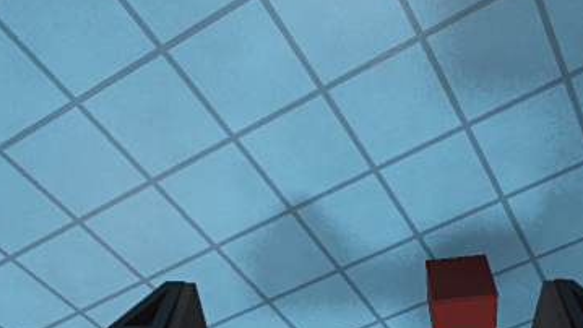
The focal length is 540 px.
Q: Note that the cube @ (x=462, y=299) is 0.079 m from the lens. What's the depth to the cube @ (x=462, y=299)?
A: That's 0.079 m.
